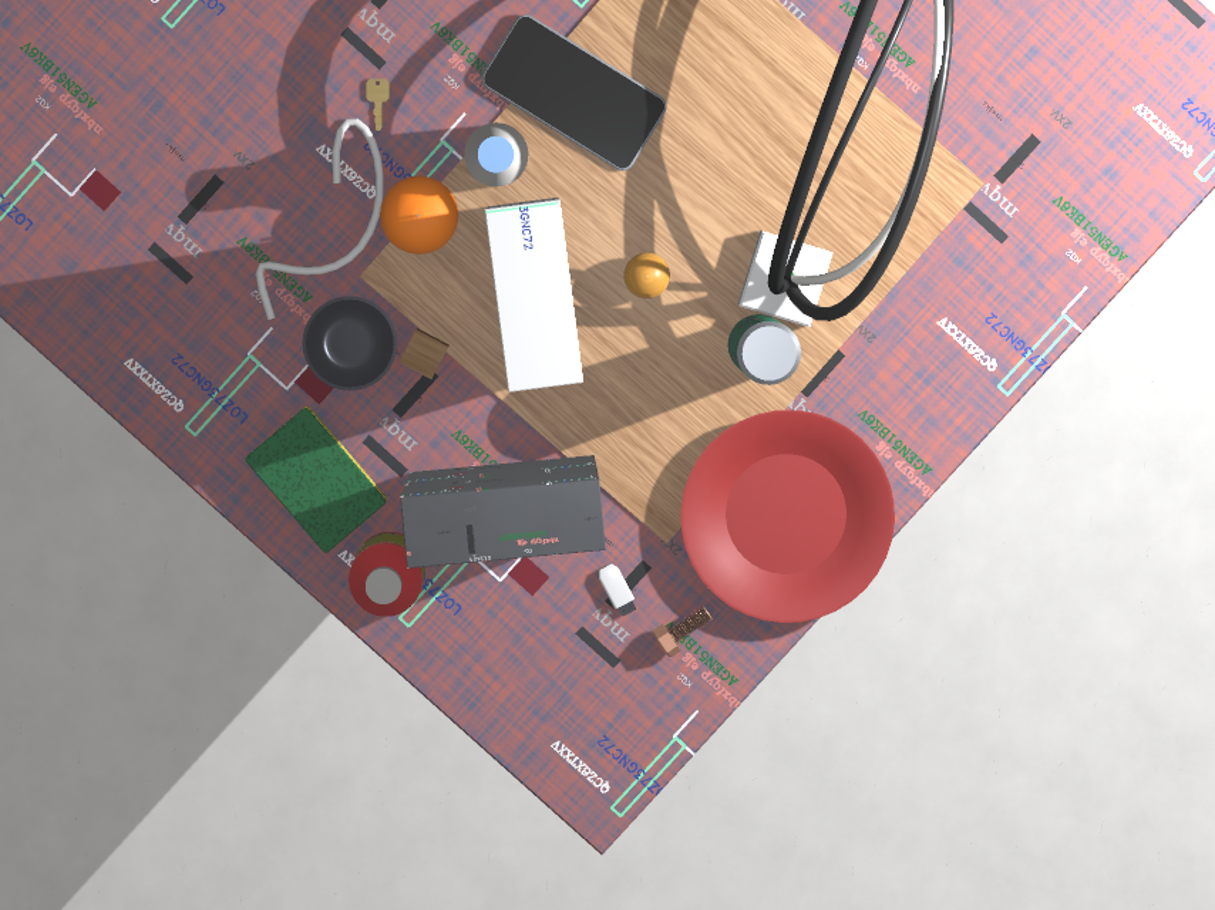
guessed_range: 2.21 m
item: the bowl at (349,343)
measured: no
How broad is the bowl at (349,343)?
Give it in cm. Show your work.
Distance from the camera ≈ 280.5 cm
Opposite edges: (303, 343), (396, 343)
Size in the image = 396 - 303 = 93 px
Focal length ≈ 3240 px
Physical size = distance from the camera * size in the image / focal length = 280.5 * 93 / 3240 = 8.1 cm
